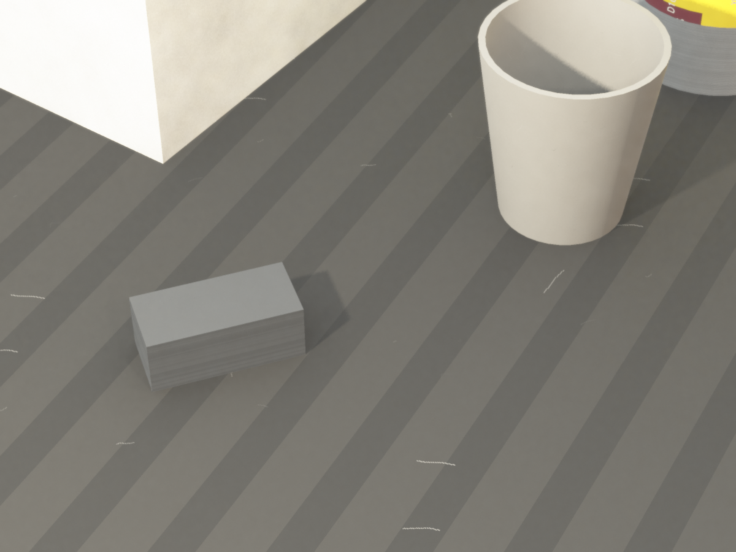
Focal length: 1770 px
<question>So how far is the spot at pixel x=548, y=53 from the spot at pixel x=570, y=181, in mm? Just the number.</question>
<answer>69</answer>
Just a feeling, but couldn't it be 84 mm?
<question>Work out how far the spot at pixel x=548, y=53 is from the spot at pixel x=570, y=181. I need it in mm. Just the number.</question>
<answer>69</answer>
